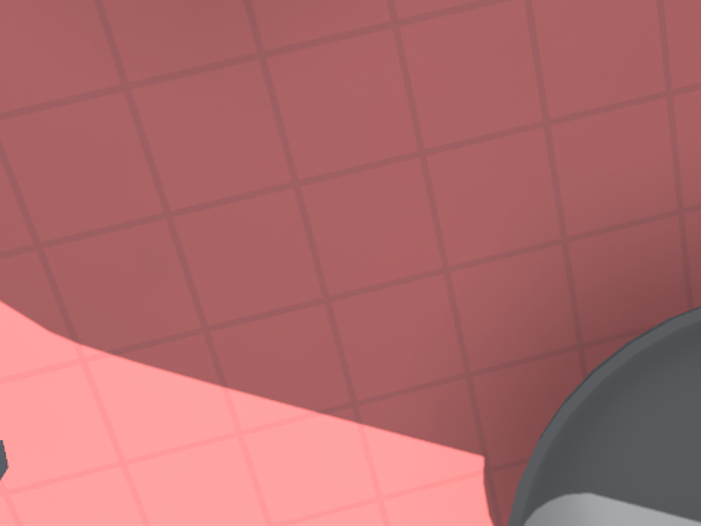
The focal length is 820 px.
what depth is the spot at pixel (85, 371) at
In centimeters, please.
about 21.3 centimetres

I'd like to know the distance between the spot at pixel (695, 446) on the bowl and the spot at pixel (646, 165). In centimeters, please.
about 8.5 centimetres

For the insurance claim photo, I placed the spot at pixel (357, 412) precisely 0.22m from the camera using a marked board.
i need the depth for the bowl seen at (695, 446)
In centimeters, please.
about 22.8 centimetres

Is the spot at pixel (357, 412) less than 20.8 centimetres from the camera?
no

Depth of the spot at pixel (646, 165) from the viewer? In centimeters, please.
about 20.1 centimetres

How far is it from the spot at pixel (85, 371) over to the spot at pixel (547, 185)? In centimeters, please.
about 12.4 centimetres

